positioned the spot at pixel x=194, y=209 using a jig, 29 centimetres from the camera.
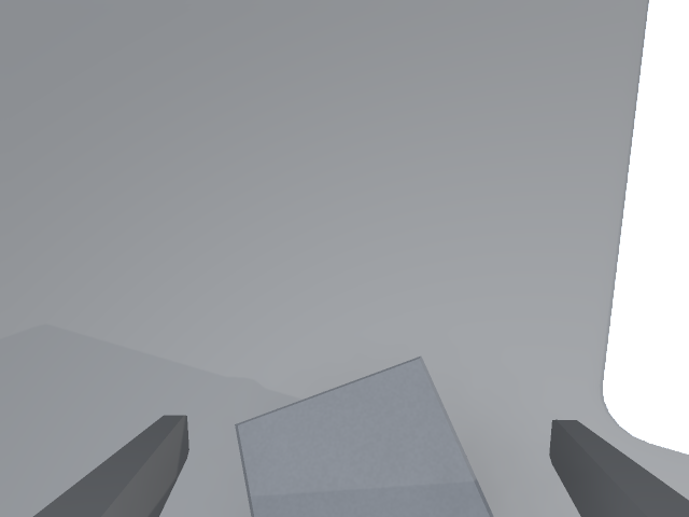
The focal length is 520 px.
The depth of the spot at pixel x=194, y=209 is 29 centimetres.
